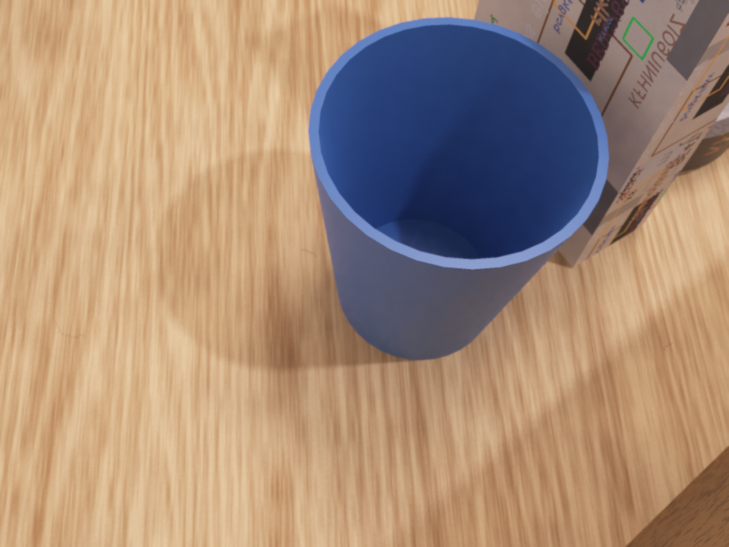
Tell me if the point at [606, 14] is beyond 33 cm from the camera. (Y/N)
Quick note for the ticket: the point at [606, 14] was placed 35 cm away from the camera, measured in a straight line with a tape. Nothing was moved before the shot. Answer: Y
